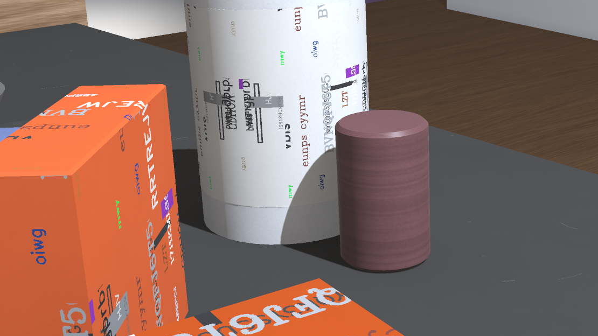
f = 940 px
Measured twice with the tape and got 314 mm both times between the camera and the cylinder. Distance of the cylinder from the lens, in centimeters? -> The camera is 31.4cm from the cylinder.
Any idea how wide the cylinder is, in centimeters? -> 3.1cm
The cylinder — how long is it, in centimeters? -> 5.7cm.
